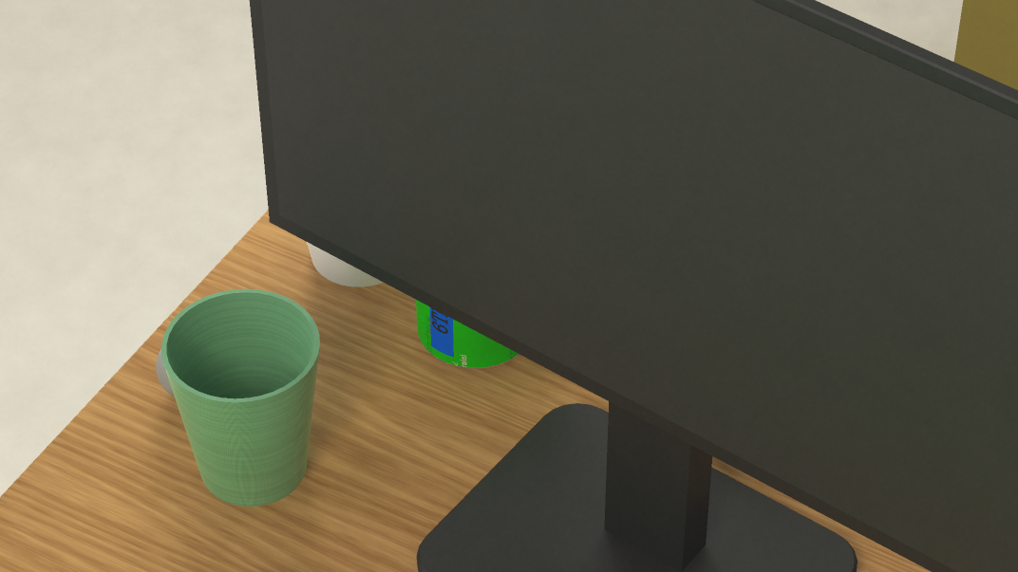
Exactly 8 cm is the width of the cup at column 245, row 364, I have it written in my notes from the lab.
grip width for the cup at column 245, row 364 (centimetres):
8
